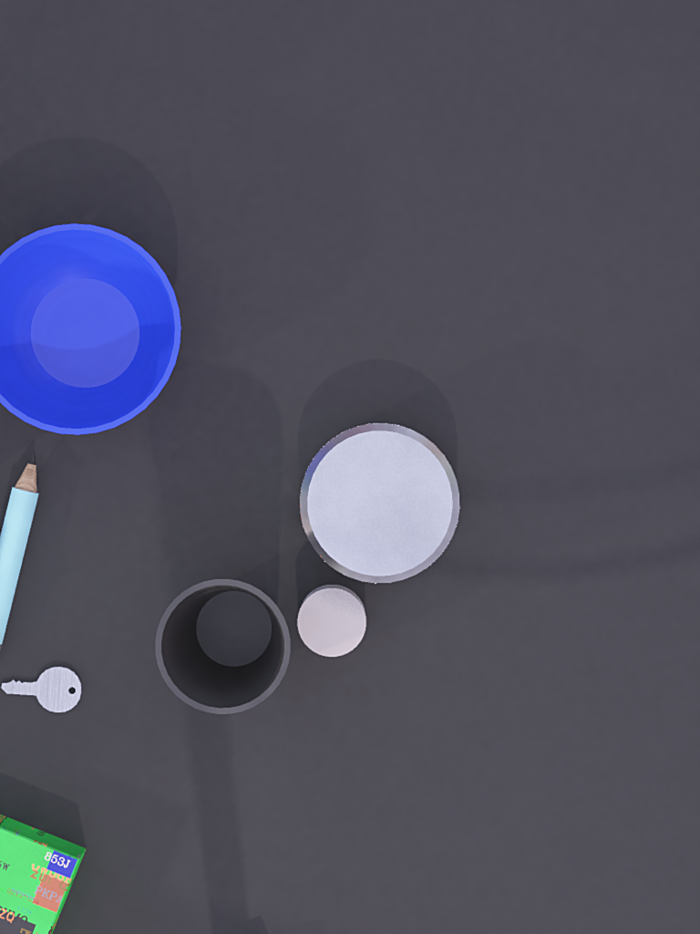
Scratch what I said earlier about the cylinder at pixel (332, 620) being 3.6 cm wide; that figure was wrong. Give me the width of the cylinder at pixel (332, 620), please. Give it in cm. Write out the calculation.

Distance ≈ 106.3 cm
Edges: (297, 620), (365, 620)
Apparent size = 365 − 297 = 68 px
Focal length ≈ 1990 px
Physical size = distance × apparent size / focal length = 106.3 × 68 / 1990 = 3.6 cm
